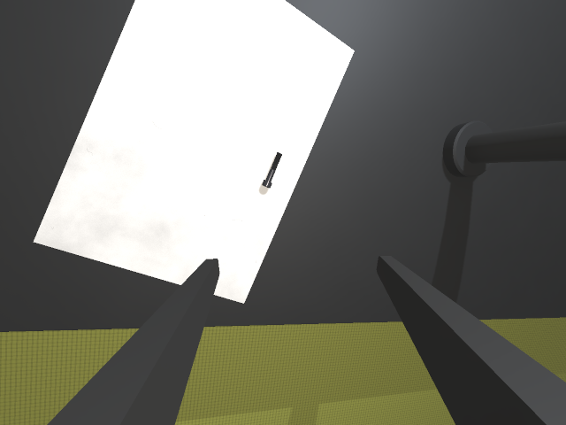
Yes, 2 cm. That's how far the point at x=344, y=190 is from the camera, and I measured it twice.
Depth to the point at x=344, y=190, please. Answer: 2 cm can't be right. It looks like about 36 cm.
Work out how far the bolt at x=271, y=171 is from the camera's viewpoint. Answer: 31.7 cm
